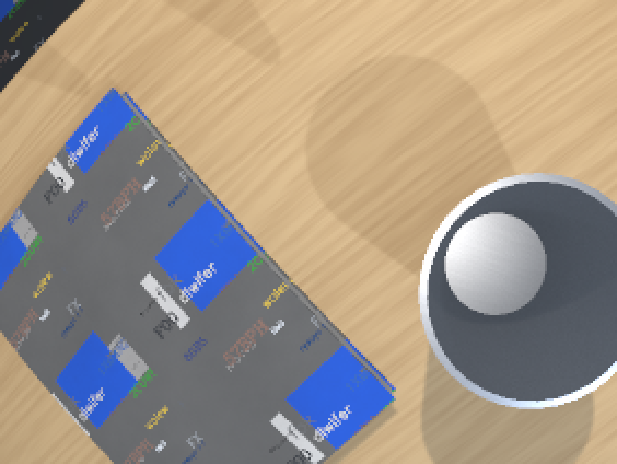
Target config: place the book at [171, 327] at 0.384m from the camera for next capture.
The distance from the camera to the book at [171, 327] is 0.319m.
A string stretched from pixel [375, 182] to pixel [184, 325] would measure 0.131m.
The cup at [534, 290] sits 0.297m from the camera.
